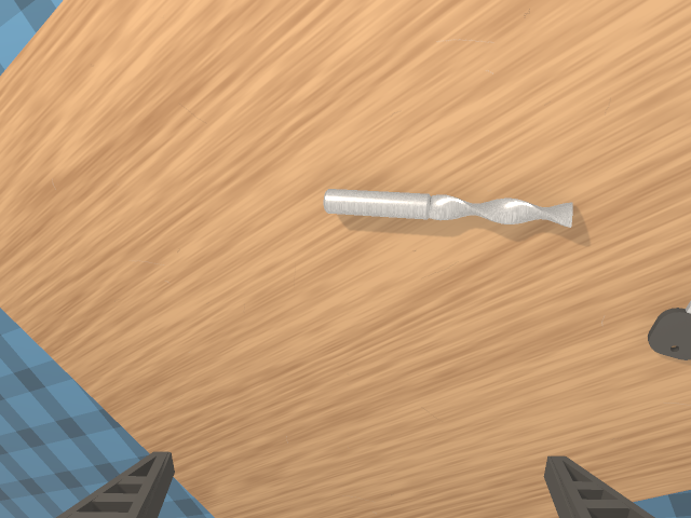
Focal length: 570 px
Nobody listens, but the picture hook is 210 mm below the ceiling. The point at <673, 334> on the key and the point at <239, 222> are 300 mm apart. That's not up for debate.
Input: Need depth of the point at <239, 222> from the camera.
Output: 411 mm
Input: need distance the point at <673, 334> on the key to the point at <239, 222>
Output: 300 mm
